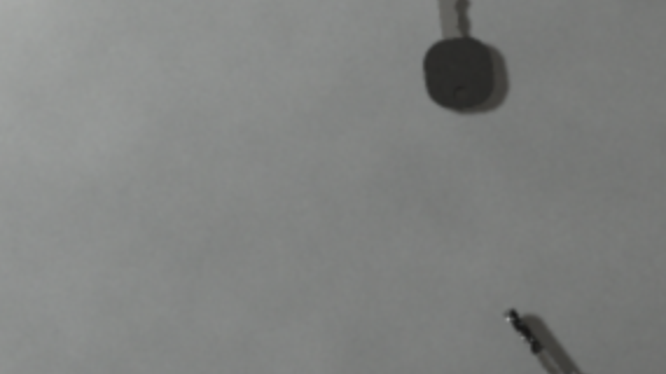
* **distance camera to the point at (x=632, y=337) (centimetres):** 21.9
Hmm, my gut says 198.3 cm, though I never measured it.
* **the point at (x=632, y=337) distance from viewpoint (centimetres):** 21.9
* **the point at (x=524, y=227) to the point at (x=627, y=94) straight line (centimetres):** 5
